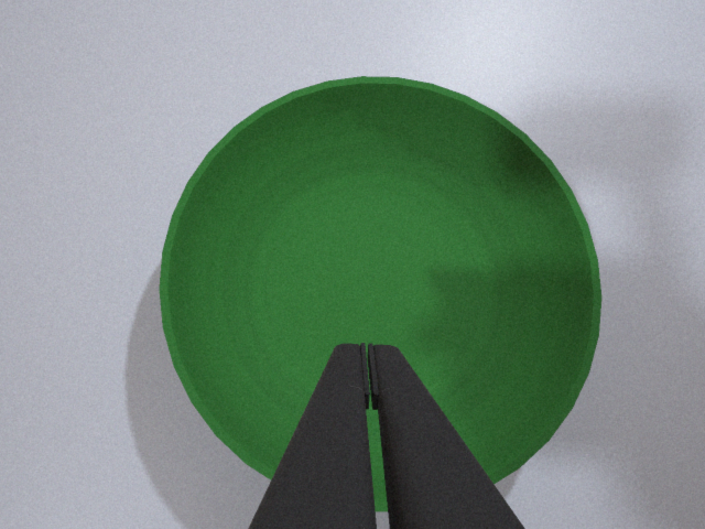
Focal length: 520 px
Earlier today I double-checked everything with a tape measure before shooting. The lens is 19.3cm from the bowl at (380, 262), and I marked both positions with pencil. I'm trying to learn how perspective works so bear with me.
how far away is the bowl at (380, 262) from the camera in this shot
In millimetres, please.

193 mm

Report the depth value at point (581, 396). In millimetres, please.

192 mm

